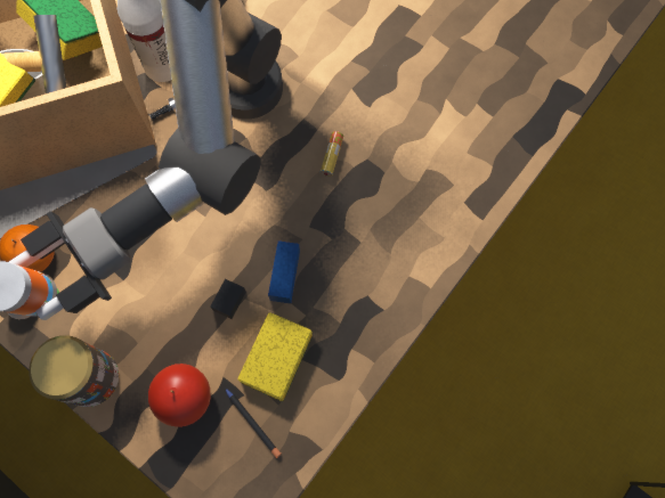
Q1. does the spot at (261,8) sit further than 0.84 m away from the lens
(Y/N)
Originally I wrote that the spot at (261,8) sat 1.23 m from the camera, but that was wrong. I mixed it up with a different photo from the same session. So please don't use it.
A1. Y

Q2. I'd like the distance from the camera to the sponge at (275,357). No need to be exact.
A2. ~0.84 m

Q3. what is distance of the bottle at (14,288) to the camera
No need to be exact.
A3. ~0.69 m

